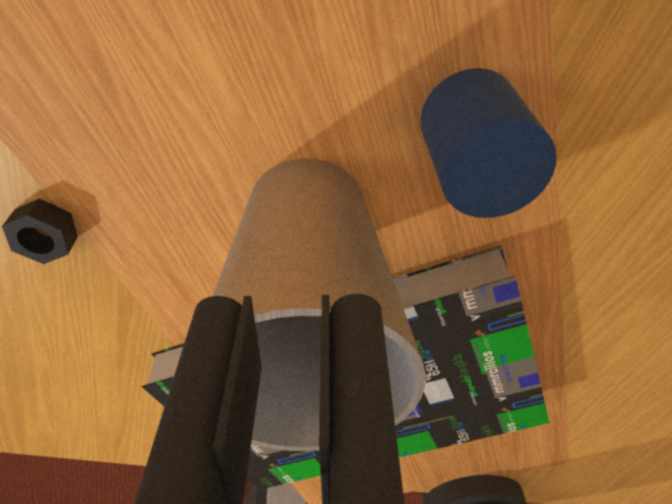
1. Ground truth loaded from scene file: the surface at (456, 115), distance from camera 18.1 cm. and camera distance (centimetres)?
18.1 cm
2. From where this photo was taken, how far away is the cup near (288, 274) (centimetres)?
Approx. 15.3 cm
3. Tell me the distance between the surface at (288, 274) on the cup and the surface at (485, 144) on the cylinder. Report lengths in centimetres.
Approx. 8.1 cm
